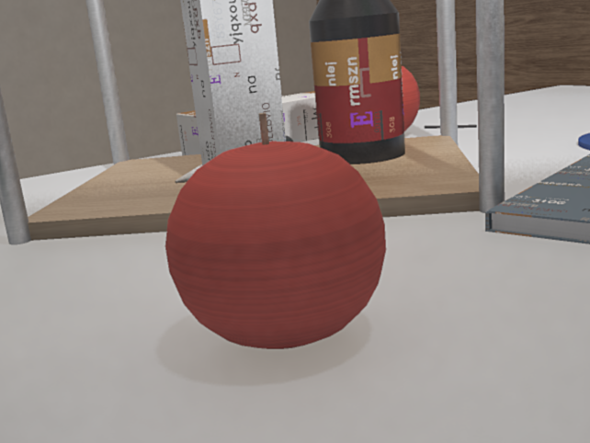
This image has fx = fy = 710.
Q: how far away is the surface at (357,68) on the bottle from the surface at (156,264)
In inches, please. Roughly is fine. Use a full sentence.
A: A string stretched from the surface at (357,68) on the bottle to the surface at (156,264) would measure 8 in.
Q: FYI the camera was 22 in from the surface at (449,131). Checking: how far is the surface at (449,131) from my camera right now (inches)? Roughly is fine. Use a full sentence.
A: The depth at the surface at (449,131) is 22 in.
